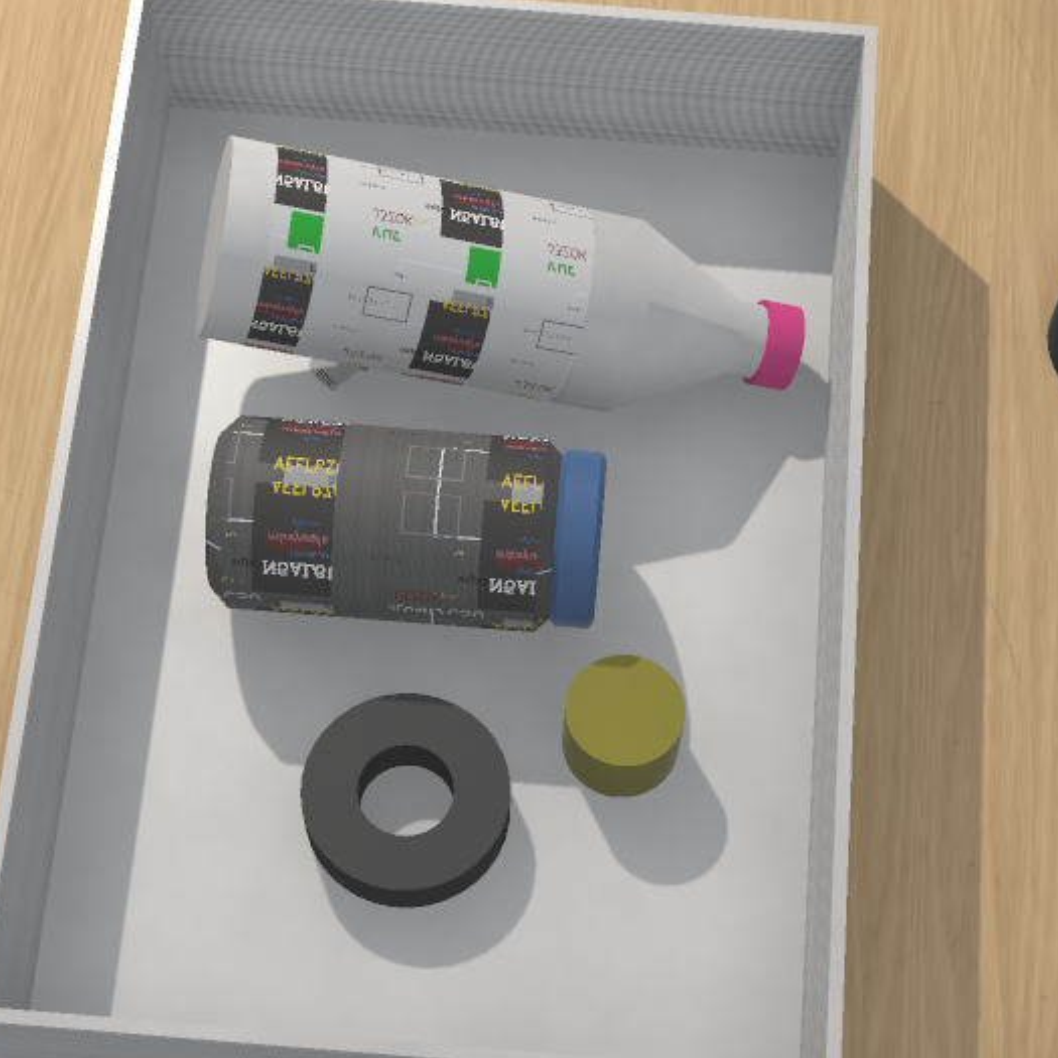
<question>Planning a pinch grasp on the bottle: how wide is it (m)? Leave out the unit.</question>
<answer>0.066</answer>
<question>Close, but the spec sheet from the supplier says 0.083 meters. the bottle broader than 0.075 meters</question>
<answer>Yes.</answer>
